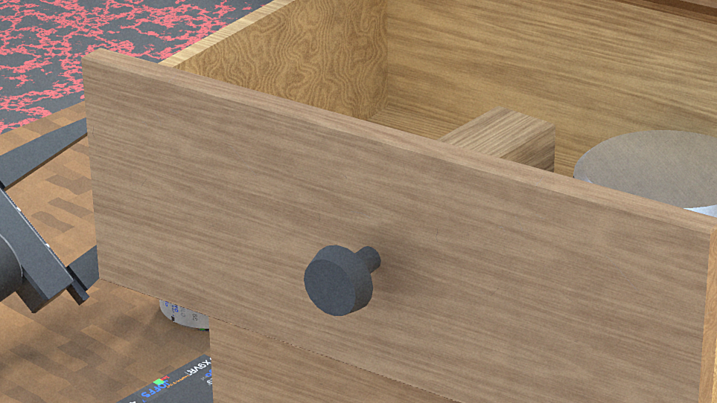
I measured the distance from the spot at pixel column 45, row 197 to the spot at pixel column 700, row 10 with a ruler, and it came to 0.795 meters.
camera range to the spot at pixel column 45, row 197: 1.828 meters
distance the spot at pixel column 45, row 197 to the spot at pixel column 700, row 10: 0.795 meters
